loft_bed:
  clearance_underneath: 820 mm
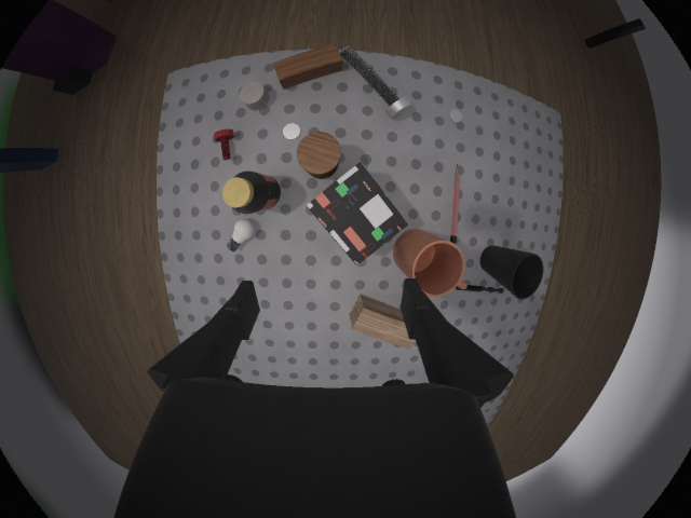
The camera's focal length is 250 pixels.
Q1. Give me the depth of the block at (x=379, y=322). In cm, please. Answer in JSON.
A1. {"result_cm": 33}

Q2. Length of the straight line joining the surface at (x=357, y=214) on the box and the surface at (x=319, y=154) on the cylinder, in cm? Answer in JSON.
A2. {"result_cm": 7.6}

